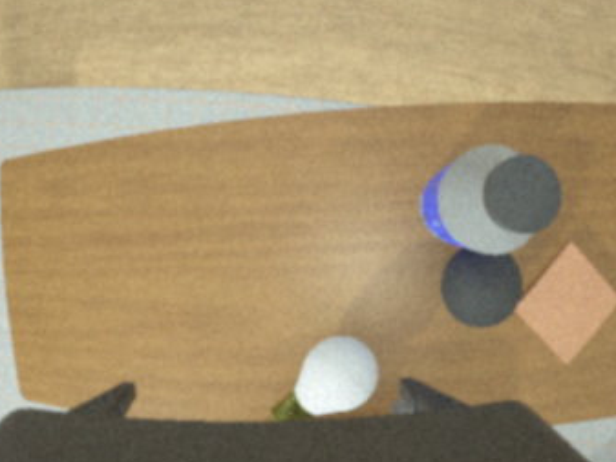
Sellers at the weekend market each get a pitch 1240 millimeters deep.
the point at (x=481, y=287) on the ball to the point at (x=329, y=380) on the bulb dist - 112 millimeters
